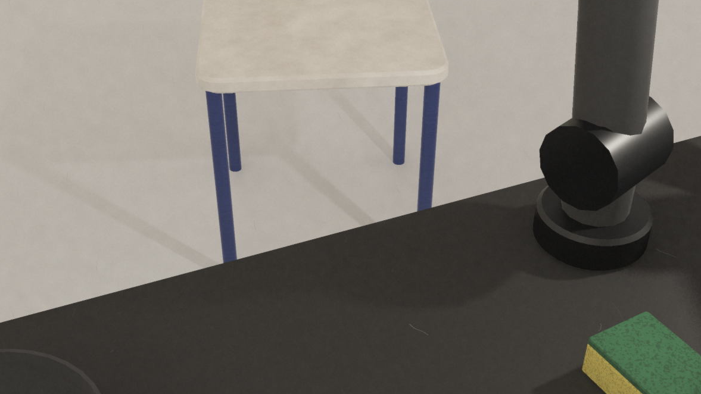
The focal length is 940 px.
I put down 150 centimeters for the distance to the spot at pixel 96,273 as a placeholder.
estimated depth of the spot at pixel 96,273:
188.8 centimeters
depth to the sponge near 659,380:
67.6 centimeters
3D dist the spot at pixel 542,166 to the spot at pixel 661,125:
10.3 centimeters
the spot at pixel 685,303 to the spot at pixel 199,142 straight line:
162.8 centimeters
